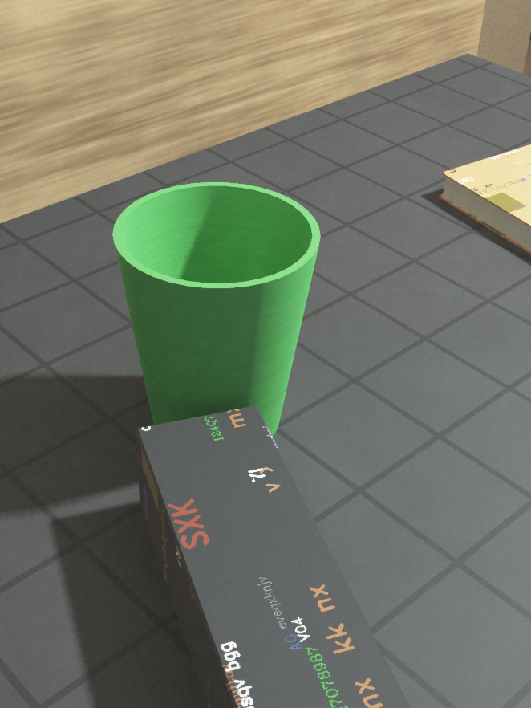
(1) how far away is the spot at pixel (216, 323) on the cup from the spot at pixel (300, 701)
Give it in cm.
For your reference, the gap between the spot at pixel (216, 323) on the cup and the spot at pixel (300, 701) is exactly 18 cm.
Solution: I get 18 cm.
